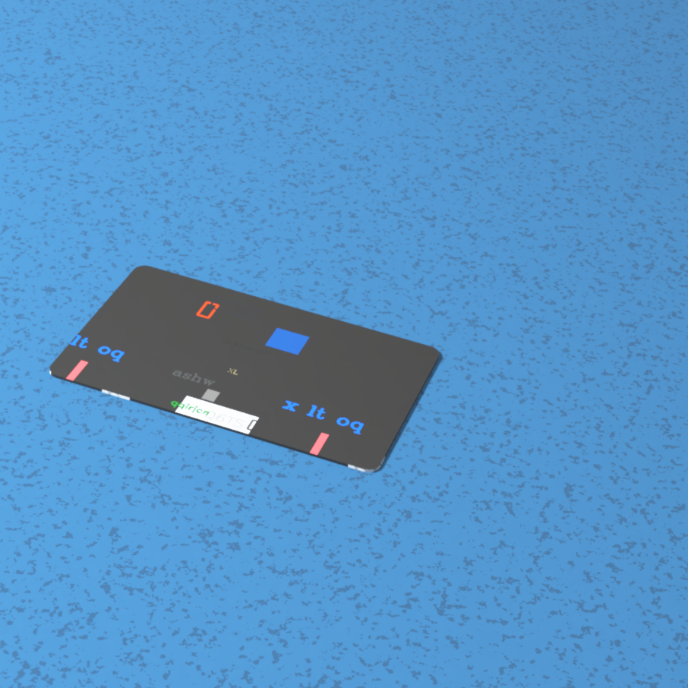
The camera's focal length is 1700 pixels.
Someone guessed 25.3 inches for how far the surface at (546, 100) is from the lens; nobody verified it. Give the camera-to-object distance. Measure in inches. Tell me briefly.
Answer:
22 inches from the camera.
